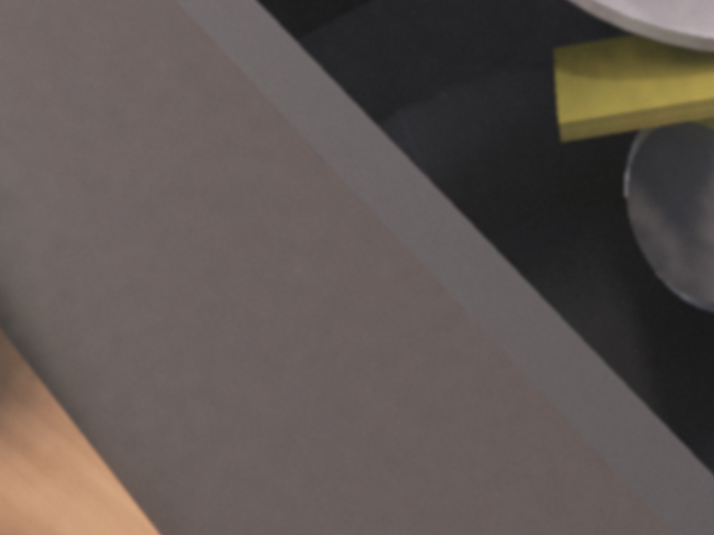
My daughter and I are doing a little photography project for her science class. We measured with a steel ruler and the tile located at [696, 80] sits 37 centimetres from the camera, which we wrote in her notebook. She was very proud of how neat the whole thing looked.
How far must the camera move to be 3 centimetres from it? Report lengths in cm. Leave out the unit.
34

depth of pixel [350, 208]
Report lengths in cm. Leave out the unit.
24.6

